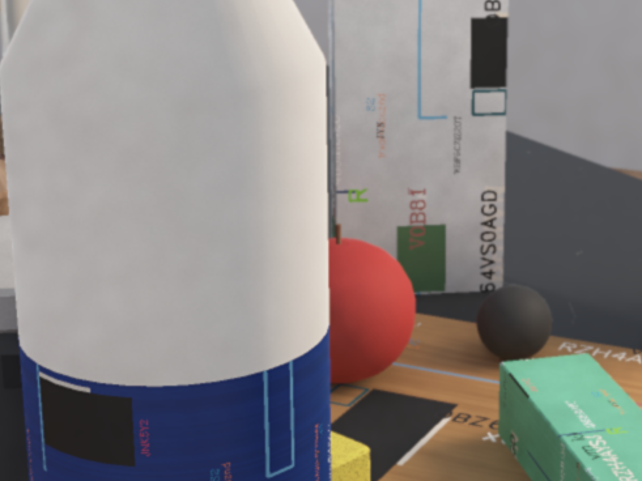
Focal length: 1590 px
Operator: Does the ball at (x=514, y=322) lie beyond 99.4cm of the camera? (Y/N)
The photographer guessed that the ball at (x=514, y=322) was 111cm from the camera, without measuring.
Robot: N
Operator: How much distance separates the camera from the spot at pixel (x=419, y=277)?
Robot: about 92.7cm
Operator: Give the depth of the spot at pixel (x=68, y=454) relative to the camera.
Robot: about 43.9cm
